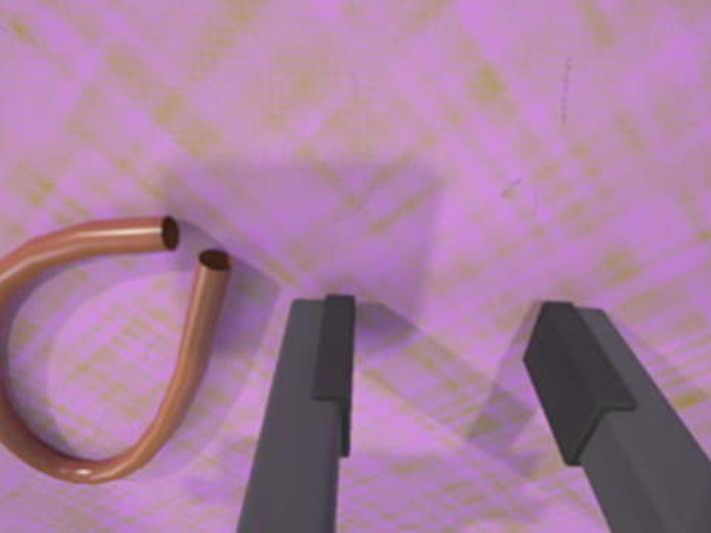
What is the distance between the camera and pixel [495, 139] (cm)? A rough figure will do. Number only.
7
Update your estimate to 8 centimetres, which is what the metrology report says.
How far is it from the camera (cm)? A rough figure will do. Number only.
8
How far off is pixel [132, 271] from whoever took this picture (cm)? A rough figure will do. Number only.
10
